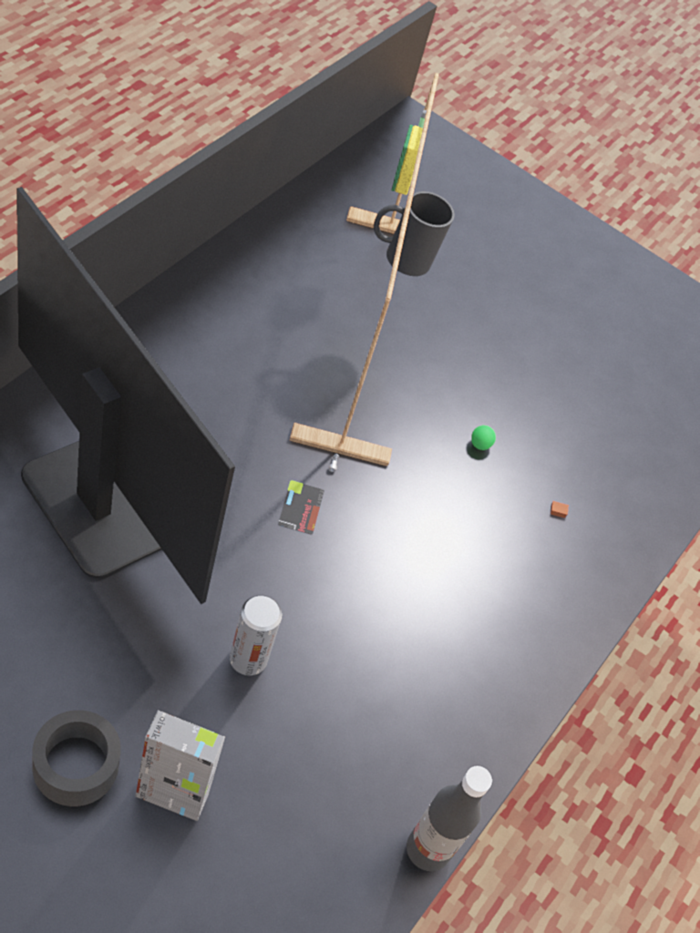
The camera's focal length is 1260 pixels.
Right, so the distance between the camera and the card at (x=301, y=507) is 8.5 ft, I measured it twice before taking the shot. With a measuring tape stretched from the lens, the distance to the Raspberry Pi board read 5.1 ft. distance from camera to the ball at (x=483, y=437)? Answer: Depth: 9 ft.
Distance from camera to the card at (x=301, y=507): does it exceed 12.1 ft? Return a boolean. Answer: false
